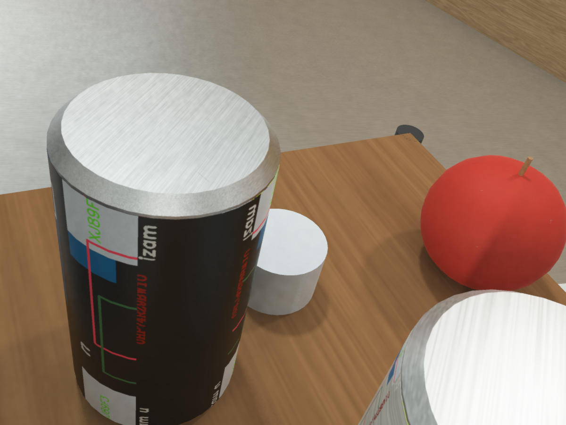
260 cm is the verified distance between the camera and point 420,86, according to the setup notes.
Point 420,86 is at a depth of 260 cm.
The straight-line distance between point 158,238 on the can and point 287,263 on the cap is 11.4 cm.
